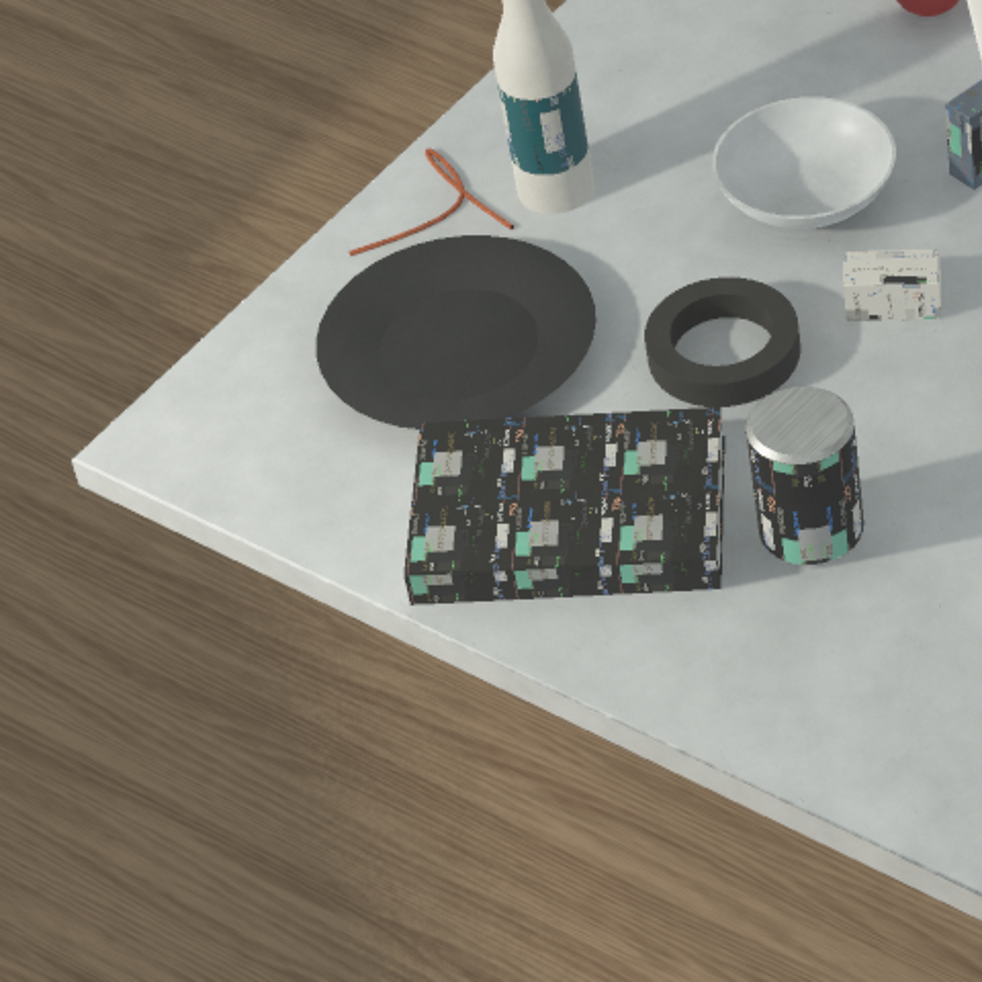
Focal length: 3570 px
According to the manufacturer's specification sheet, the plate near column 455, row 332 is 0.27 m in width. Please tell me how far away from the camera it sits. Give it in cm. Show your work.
Real size ≈ 27.0 cm (given)
Edge pixels: (315, 347), (593, 313)
Size in pixels = √((593 − 315)² + (347 − 313)²) = 280 px
Distance from the camera = focal length × real size ÷ size in pixels = 3570 × 27.0 ÷ 280 = 344.2 cm
